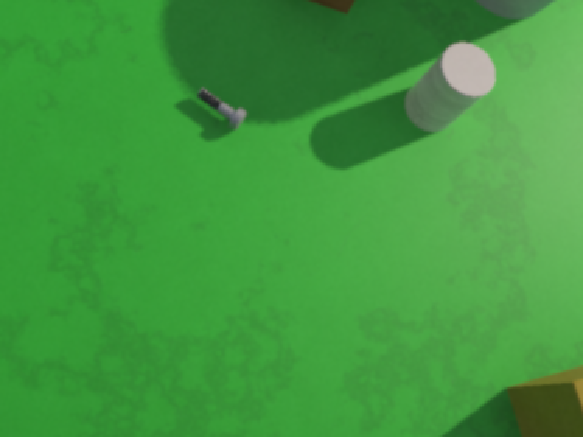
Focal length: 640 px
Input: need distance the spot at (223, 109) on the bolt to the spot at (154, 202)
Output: The Euclidean distance from the spot at (223, 109) on the bolt to the spot at (154, 202) measures 4.9 cm.
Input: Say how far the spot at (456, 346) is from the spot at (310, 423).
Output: From the spot at (456, 346) to the spot at (310, 423) it is 7.2 cm.
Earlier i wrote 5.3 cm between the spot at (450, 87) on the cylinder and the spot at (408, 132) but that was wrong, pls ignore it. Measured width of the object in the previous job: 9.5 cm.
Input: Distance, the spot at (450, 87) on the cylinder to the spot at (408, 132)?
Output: The vector from the spot at (450, 87) on the cylinder to the spot at (408, 132) has a length of 3.3 cm.
